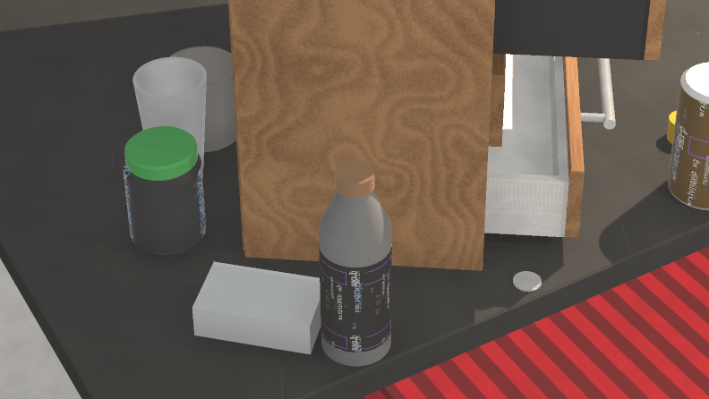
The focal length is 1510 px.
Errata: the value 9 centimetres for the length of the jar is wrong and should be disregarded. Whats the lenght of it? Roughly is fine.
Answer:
Around 11 centimetres, longest side.
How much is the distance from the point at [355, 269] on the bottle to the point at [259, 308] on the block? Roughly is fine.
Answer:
Estimated: 11 centimetres.
